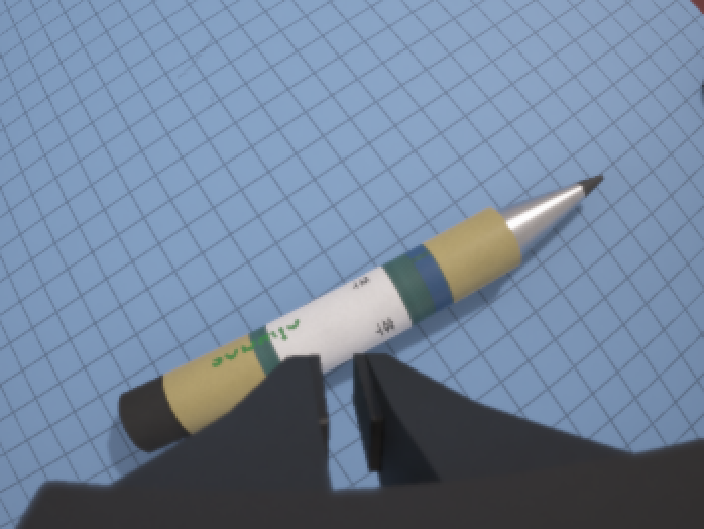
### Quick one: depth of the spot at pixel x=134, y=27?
I'd say 6.8in.

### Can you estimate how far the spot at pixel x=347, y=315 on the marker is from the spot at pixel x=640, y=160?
~3.8in

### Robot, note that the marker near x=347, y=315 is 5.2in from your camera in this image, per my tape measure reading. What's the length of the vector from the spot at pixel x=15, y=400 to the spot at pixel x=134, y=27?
It comes to 4.5in.

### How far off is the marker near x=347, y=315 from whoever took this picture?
According to the information above, 5.2in.

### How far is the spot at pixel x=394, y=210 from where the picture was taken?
That's 6in.

